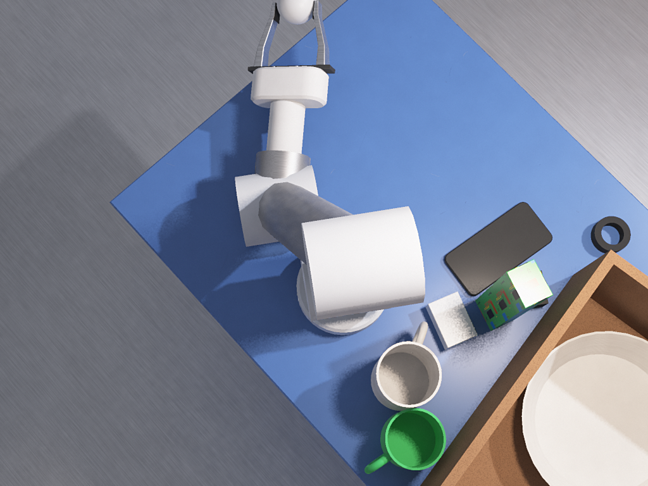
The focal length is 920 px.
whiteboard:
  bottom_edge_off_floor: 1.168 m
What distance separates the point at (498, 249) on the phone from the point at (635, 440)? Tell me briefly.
I'd say 0.319 m.
